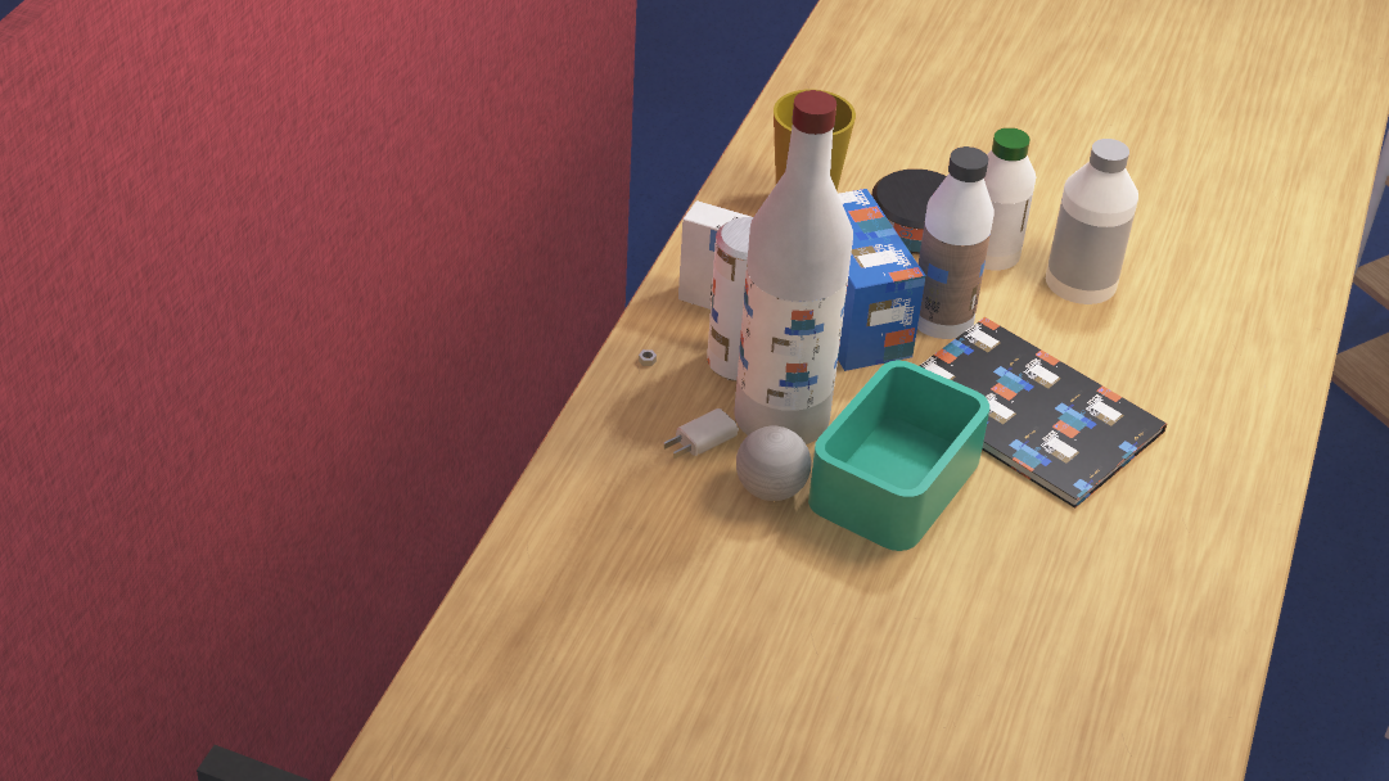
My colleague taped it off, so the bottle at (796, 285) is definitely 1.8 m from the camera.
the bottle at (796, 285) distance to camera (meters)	1.8
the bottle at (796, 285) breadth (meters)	0.09
